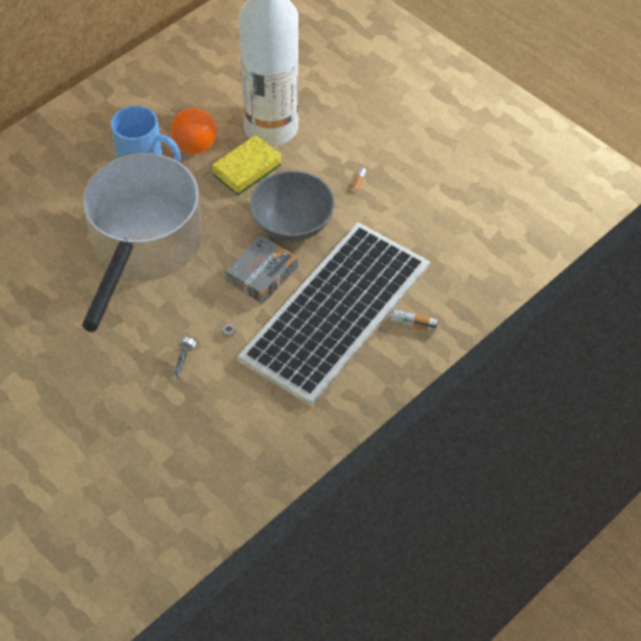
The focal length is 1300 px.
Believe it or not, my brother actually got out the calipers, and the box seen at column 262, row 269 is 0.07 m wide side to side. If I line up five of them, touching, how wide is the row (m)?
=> 0.35 m
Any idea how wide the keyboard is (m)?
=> Approx. 0.1 m
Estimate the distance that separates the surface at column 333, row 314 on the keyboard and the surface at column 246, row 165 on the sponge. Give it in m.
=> Approx. 0.24 m
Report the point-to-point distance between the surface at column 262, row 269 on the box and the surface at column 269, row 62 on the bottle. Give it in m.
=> Approx. 0.24 m
